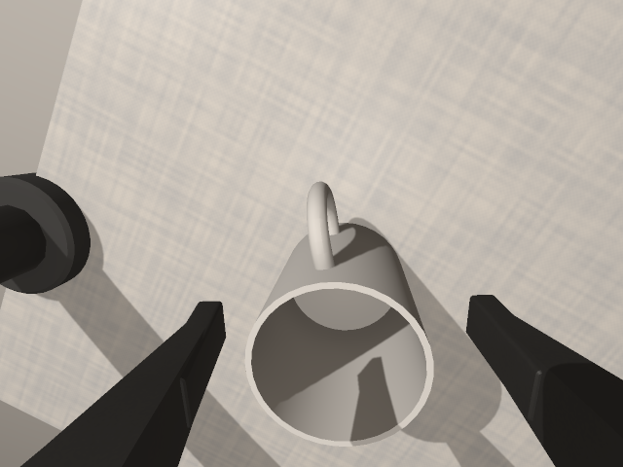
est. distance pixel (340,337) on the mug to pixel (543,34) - 230 millimetres.
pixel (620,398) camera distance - 75 millimetres.
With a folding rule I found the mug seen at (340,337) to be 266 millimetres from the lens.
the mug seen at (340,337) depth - 266 millimetres.
